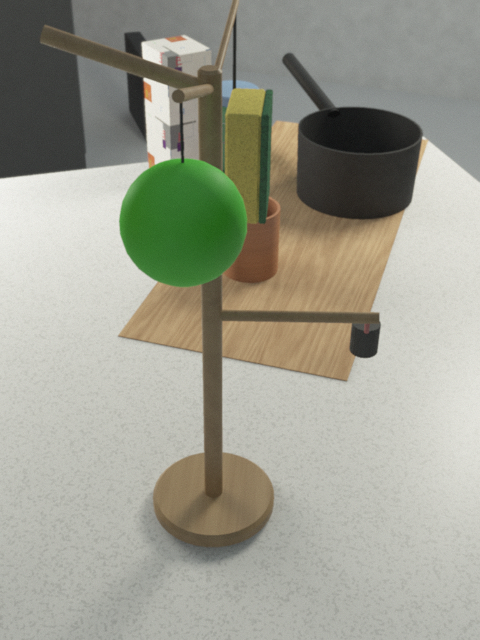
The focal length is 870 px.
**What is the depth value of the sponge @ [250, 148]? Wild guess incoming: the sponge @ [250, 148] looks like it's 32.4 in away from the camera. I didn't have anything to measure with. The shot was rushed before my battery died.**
26.9 in.

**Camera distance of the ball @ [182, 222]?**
16.6 in.

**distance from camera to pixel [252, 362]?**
35.7 in.

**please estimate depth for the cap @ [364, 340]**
25.1 in.

